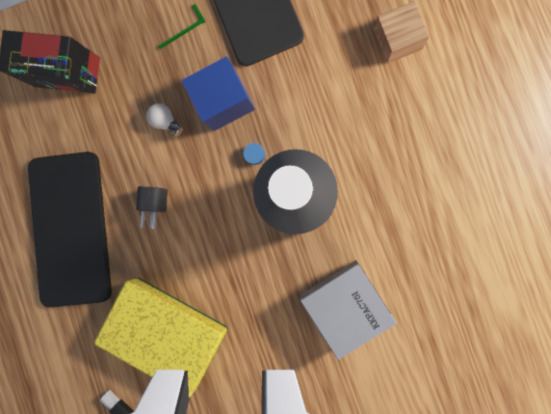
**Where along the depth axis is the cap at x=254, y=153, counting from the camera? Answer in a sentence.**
The cap at x=254, y=153 has a depth from the camera of 0.527 metres.

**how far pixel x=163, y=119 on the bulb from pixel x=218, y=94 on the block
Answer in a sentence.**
The distance from pixel x=163, y=119 on the bulb to pixel x=218, y=94 on the block is 0.071 metres.

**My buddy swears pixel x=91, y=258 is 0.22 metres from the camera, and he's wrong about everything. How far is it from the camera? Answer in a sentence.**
Relative to the camera, pixel x=91, y=258 sits at a depth of 0.548 metres.

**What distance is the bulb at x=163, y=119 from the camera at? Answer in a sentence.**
Along the camera's viewing axis, the bulb at x=163, y=119 is 0.529 metres out.

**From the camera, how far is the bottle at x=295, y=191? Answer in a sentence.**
The camera depth at the bottle at x=295, y=191 is 0.36 metres.

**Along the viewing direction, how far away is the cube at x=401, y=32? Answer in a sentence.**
The cube at x=401, y=32 is at a depth of 0.492 metres.

